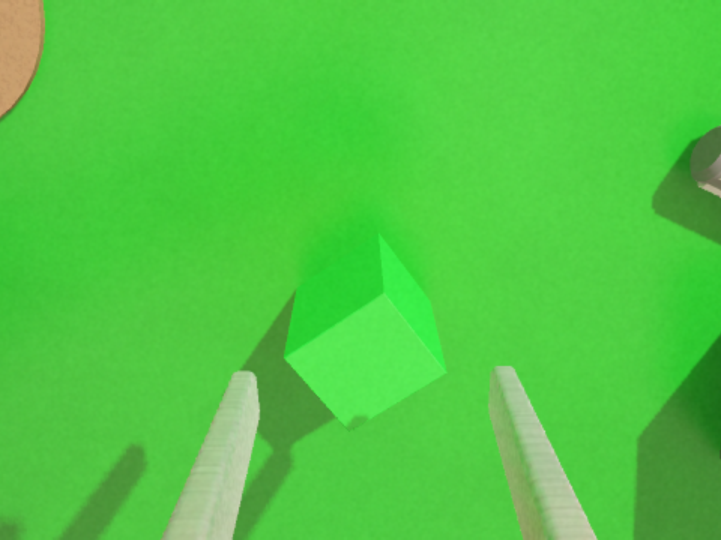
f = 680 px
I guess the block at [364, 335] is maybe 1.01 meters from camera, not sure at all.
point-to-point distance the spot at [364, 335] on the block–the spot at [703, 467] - 0.21 meters
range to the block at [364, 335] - 0.24 meters
